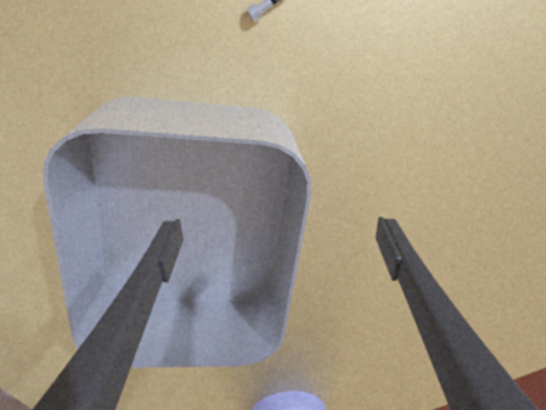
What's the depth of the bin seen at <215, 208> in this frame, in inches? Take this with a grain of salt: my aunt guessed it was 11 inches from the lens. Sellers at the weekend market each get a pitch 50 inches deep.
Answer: about 10.7 inches
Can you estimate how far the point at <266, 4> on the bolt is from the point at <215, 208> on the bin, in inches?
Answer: about 5.7 inches
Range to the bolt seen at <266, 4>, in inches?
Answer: about 7.8 inches
